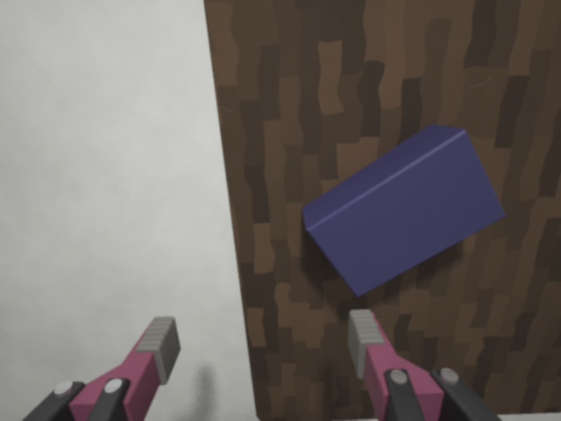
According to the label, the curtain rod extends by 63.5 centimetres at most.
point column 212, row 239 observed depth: 18.5 centimetres
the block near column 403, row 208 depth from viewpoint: 14 centimetres
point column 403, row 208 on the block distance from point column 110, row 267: 18.6 centimetres
